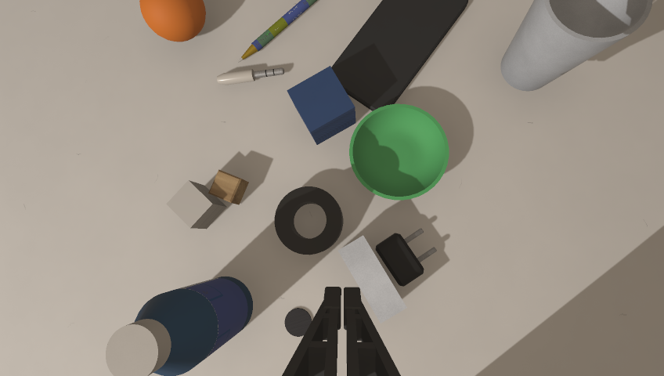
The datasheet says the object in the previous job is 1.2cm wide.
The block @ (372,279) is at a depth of 27.7cm.
